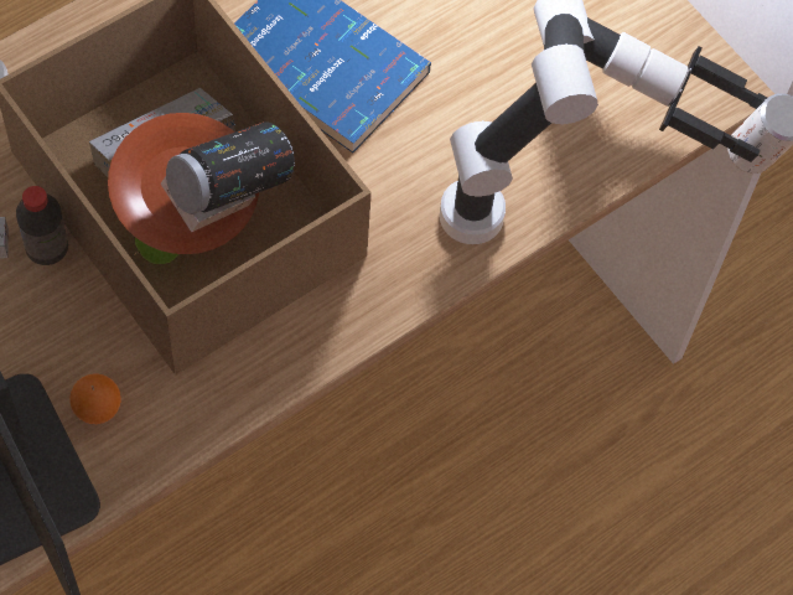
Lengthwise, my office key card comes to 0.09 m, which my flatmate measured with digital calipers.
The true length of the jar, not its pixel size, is 0.16 m.
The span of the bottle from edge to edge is 0.05 m.
